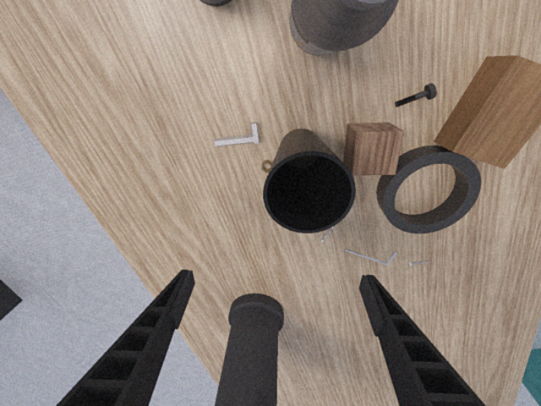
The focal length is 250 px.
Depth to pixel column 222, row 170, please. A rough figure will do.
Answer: 30cm
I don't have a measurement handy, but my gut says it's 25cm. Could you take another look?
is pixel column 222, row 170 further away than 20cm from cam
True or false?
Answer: true
